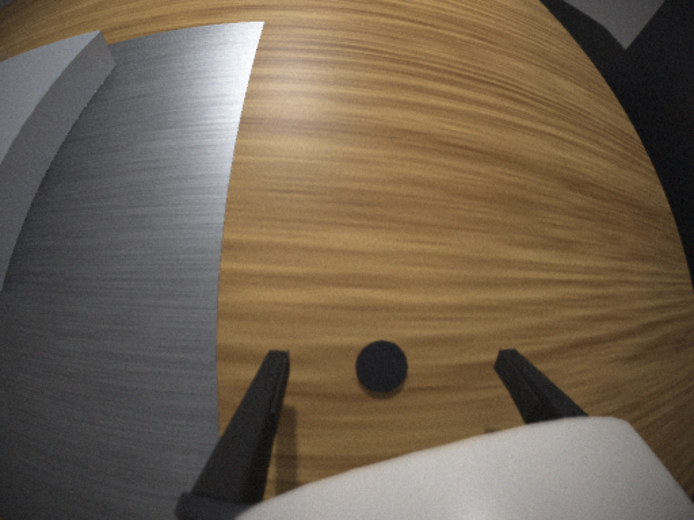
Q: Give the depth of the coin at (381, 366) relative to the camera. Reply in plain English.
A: The camera depth at the coin at (381, 366) is 11.5 cm.
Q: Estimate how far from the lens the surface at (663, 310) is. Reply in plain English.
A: In camera coordinates, the surface at (663, 310) has a depth of 15.3 cm.
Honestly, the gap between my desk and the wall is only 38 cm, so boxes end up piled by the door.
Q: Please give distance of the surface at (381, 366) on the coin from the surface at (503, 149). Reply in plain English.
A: Measured in 3D, the distance from the surface at (381, 366) on the coin to the surface at (503, 149) is 14.8 cm.
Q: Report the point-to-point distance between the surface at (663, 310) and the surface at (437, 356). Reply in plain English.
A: The direct distance between the surface at (663, 310) and the surface at (437, 356) works out to 21.3 cm.
